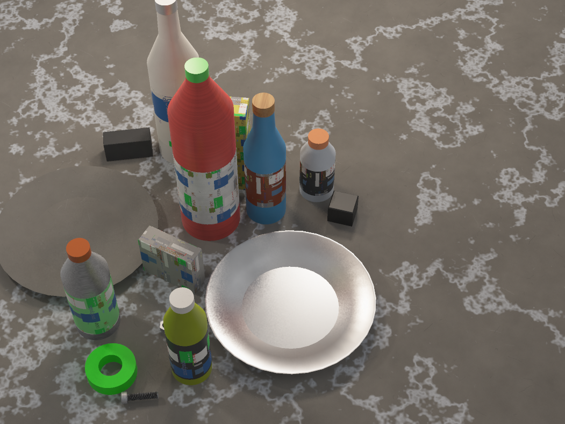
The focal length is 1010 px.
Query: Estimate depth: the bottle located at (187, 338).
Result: The depth is 1.24 m.
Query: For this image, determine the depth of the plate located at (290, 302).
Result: 1.41 m.
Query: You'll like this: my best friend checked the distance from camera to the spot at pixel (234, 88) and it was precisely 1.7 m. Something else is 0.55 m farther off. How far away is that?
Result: That comes to 2.25 m.
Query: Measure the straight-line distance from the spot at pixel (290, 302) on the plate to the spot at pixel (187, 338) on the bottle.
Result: 0.22 m
